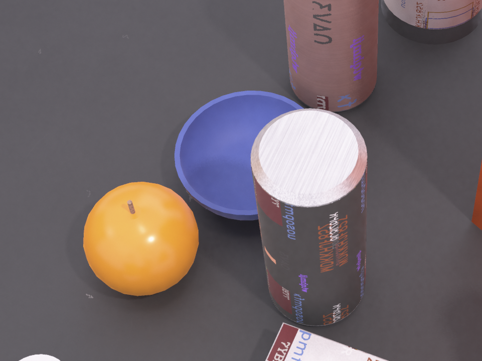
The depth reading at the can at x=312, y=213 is 514 millimetres.
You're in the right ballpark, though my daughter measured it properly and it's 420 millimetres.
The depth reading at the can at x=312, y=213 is 420 millimetres.
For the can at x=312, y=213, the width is 42 millimetres.
